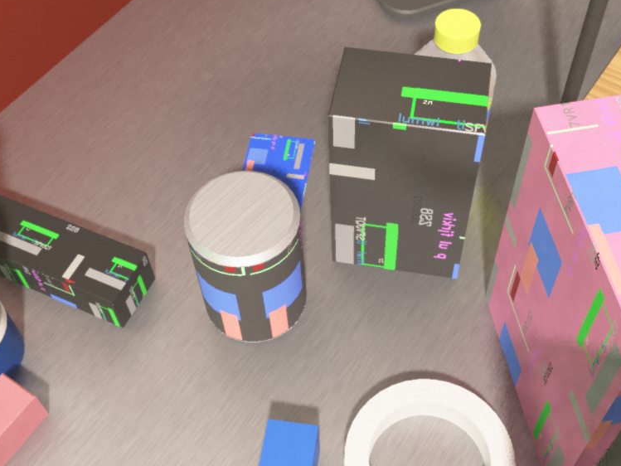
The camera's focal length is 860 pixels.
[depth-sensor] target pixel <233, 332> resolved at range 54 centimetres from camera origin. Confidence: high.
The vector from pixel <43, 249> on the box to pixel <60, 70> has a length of 20 centimetres.
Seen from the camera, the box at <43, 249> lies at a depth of 55.5 centimetres.
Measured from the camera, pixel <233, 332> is 54 centimetres away.
